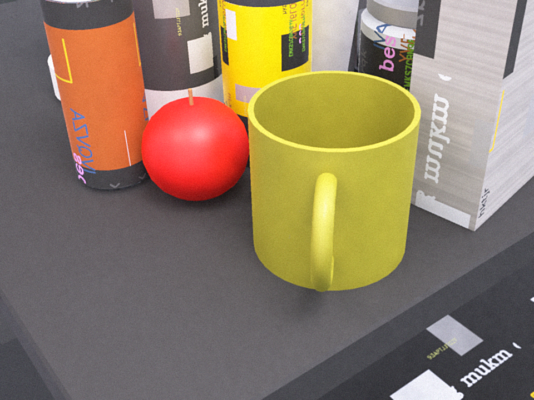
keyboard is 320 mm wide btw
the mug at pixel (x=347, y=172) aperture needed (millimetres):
86
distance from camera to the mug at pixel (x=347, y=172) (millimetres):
335
